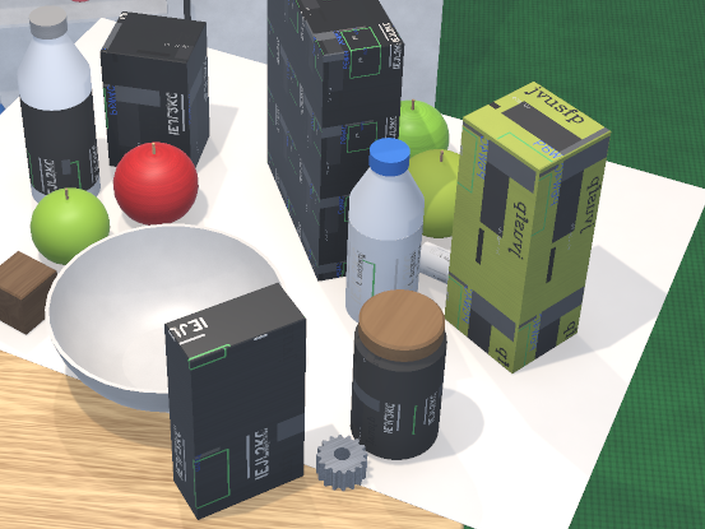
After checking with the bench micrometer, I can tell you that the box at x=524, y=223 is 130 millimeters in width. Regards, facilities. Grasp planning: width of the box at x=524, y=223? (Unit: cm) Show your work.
Physical size: about 13.0 cm (given)
Answer: 13.0 cm
